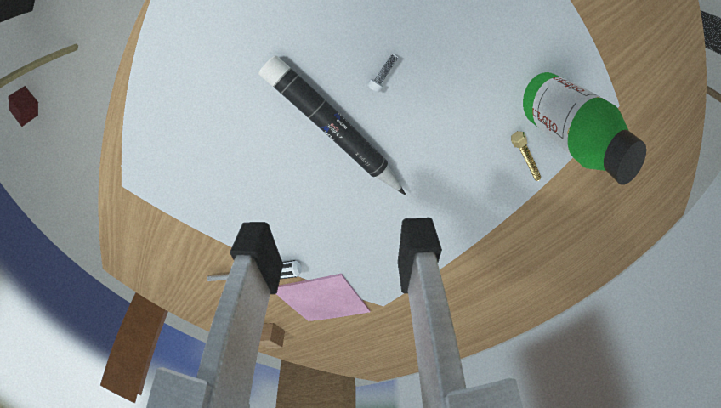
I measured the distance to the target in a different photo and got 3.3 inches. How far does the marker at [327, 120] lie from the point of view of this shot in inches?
6.4 inches

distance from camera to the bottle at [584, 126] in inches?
4.1 inches

